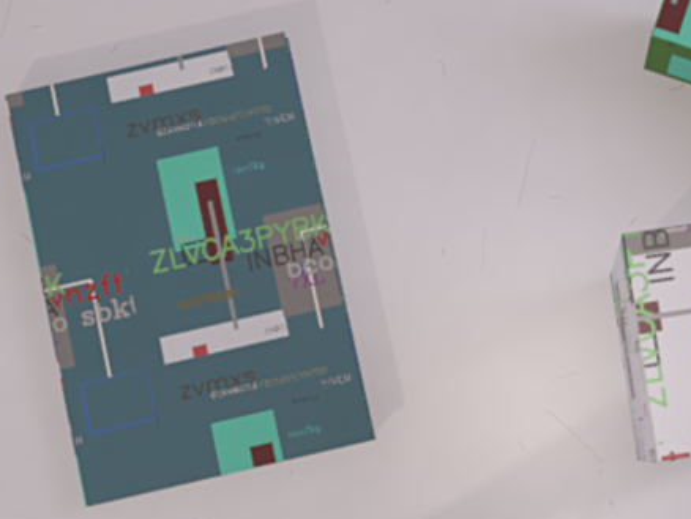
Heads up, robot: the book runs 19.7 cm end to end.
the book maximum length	19.7 cm
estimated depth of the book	76 cm
